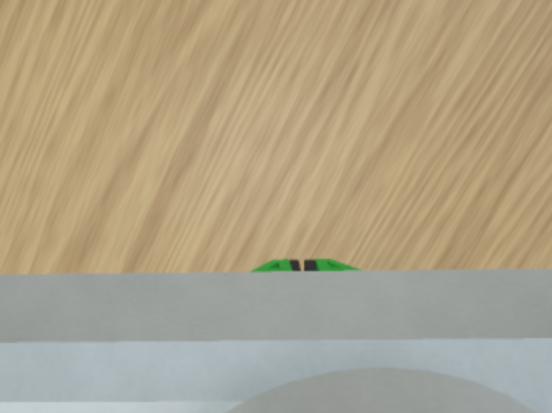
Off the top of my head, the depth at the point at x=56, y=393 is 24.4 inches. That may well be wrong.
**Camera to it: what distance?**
Looks like 2.5 inches.

